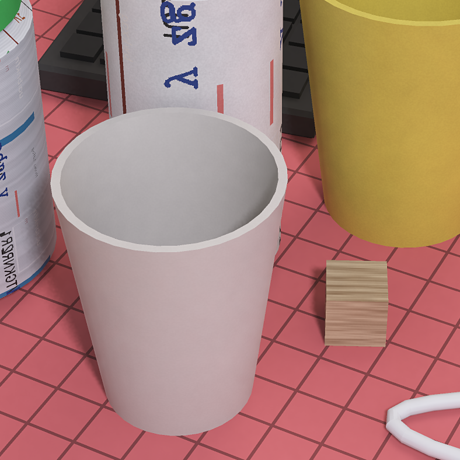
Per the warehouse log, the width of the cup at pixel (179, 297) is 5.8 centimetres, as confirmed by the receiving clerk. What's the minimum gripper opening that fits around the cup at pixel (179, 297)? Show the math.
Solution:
True size = 5.8 cm (from the question)
No estimate is needed, so the answer is 5.8 cm.
